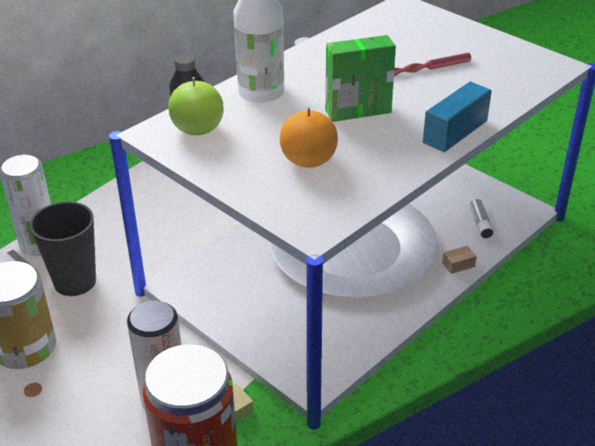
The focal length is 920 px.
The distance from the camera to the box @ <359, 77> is 101.5 cm.
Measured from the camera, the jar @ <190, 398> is 85.4 cm away.
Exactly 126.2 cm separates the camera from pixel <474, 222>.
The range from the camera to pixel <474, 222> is 126.2 cm.
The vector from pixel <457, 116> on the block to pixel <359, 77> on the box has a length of 11.8 cm.
